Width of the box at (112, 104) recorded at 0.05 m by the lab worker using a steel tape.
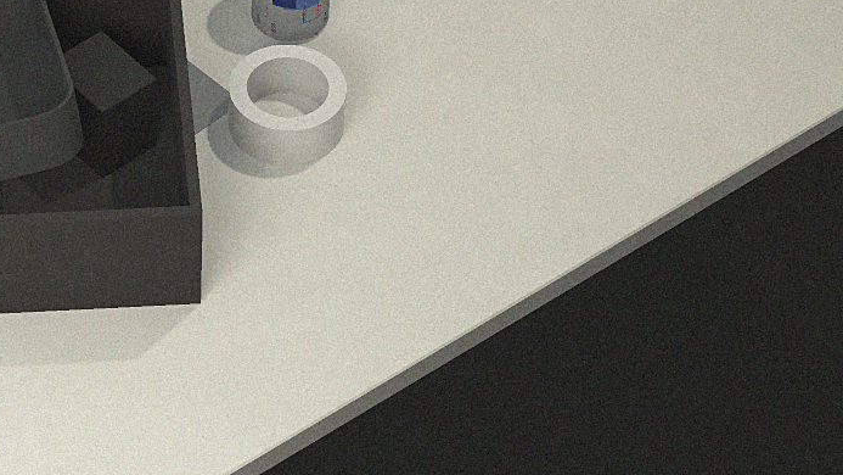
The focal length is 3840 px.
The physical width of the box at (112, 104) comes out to 0.05 m.
